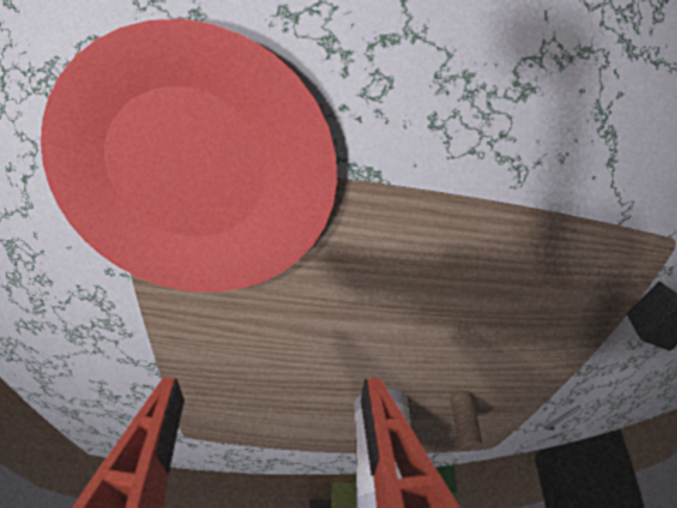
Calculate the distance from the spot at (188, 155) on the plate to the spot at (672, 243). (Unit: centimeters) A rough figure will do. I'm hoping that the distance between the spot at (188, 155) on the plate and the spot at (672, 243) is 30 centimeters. 40
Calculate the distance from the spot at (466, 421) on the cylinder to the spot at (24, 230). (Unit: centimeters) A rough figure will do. 44
